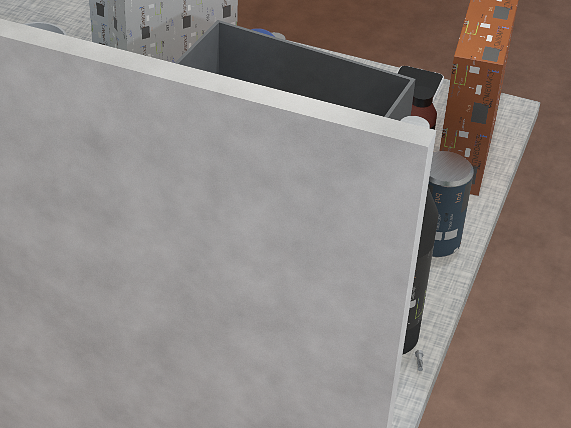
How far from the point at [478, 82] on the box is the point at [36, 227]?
0.679 m
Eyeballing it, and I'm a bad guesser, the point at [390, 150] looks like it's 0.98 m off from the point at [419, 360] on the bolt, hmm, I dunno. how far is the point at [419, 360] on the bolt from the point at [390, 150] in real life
0.596 m
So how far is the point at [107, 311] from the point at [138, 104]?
0.233 m
